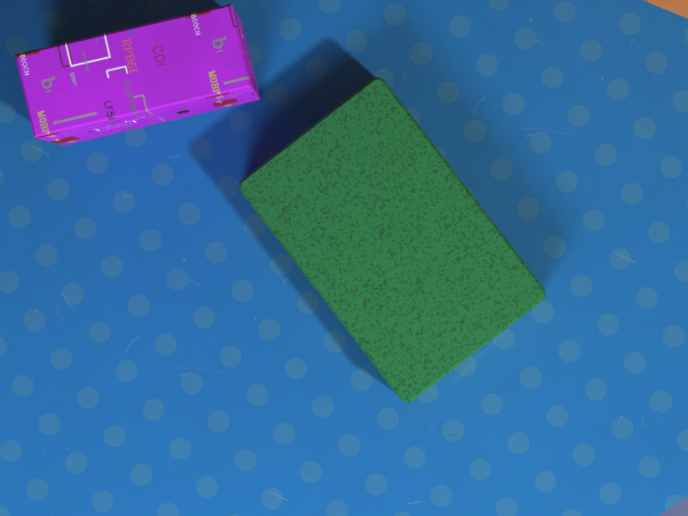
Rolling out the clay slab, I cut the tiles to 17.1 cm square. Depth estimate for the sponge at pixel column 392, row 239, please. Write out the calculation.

Actual size ≈ 10.5 cm
Edge pixels: (307, 129), (477, 350)
Size in the image = √((477 - 307)² + (350 - 129)²) = 279 px
Focal length ≈ 2400 px
Depth = focal length · actual size / size in the image = 2400 · 10.5 / 279 = 90.3 cm
